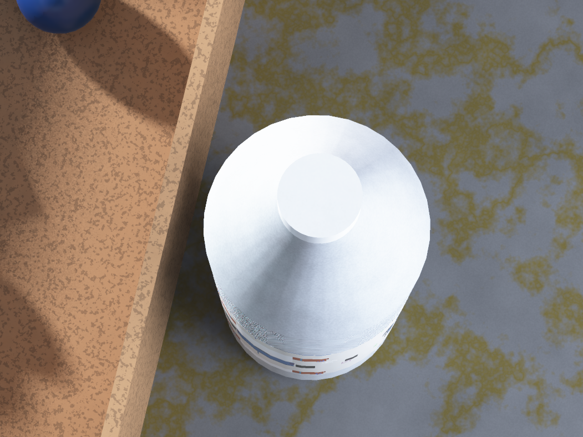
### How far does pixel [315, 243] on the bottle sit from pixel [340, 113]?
31.3 cm

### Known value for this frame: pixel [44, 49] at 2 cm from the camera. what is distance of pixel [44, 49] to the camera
It looks closer to 105.3 cm, so I'd double-check that 2 cm.

